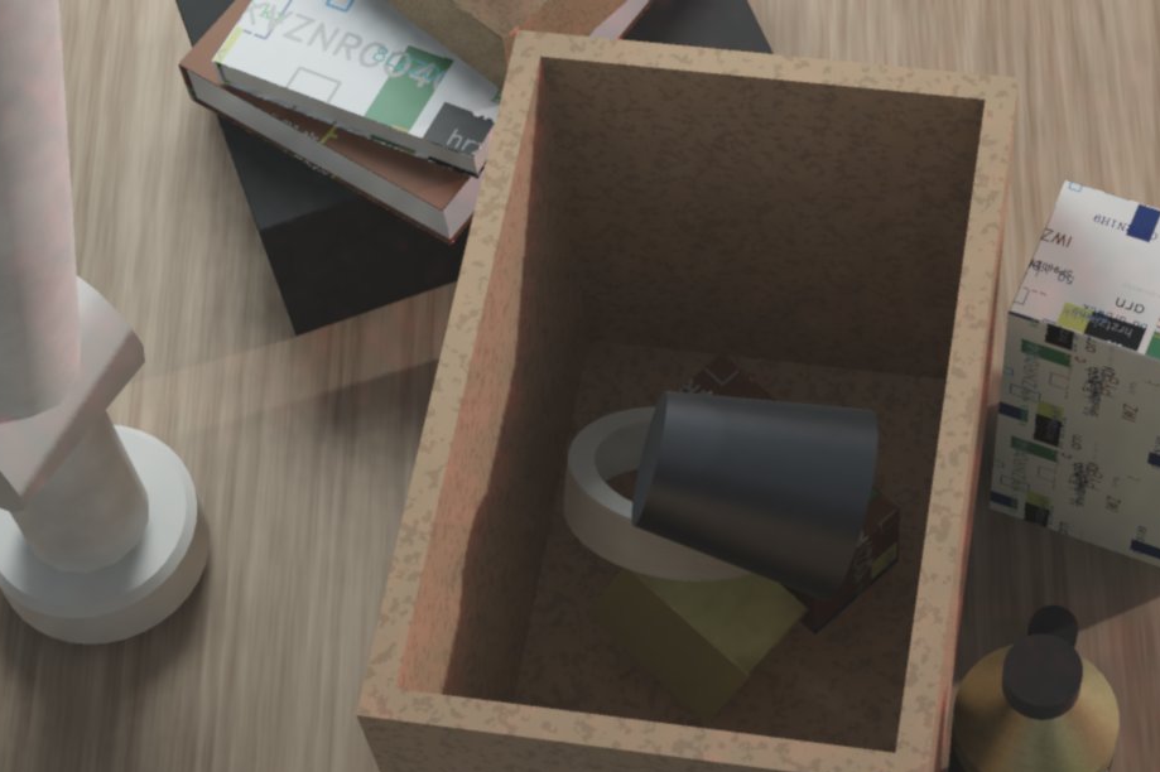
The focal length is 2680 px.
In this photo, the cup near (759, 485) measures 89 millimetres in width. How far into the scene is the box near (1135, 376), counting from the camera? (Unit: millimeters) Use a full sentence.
The camera is separated from the box near (1135, 376) by 1063 millimetres.

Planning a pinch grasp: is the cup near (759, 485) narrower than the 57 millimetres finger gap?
no

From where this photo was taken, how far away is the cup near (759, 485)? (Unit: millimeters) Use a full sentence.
Along the camera's viewing axis, the cup near (759, 485) is 1020 millimetres out.

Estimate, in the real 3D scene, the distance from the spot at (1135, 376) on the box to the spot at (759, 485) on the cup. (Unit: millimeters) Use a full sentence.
A string stretched from the spot at (1135, 376) on the box to the spot at (759, 485) on the cup would measure 163 millimetres.

